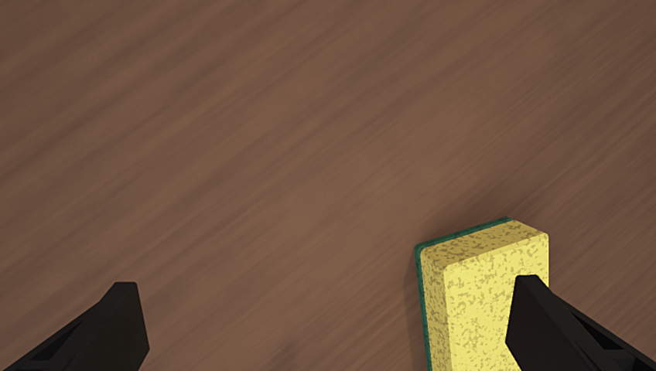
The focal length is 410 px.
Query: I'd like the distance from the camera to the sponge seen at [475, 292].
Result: 21.6 cm, roughly.
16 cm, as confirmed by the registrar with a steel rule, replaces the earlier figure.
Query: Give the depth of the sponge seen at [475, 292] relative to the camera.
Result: It's 16 cm, as stated.
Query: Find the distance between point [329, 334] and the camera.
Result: 17.3 cm.
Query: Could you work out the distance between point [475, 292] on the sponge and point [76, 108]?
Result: It comes to 15.2 cm.
